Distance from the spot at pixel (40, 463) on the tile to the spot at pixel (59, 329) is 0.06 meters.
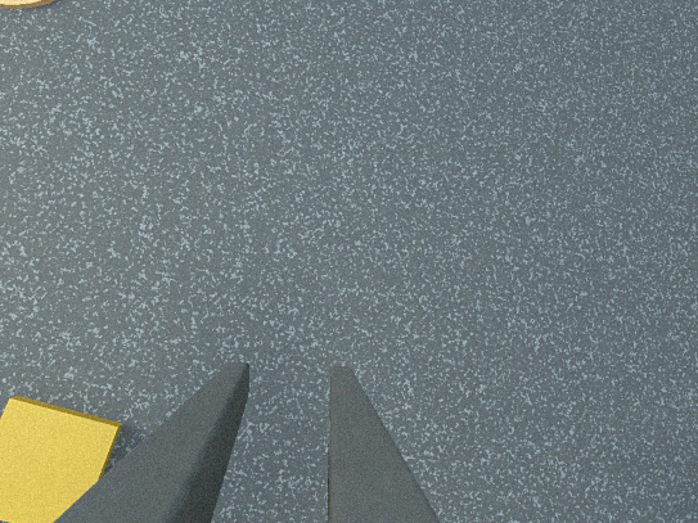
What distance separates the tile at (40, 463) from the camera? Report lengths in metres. Approximately 0.2 meters.
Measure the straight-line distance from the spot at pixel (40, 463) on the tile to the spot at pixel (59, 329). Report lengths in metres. 0.06 meters.
